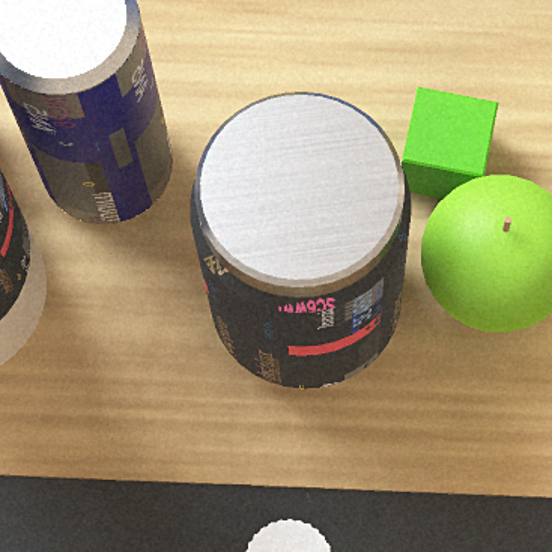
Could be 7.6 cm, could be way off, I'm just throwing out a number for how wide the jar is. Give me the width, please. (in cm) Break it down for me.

Distance ≈ 58.5 cm
Edges: (201, 263), (409, 215)
Apparent size = √((409 − 201)² + (263 − 215)²) = 213 px
Focal length ≈ 1740 px
Physical size = distance × apparent size / focal length = 58.5 × 213 / 1740 = 7.2 cm
